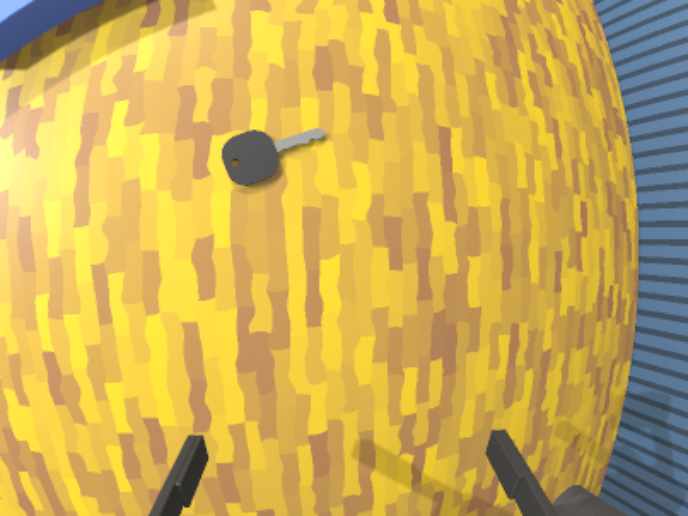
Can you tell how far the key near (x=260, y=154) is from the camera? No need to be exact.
18 cm
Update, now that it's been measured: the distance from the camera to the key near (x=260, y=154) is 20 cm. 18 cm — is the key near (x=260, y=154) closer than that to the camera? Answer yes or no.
No
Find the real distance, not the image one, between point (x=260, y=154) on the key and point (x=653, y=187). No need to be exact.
59 cm
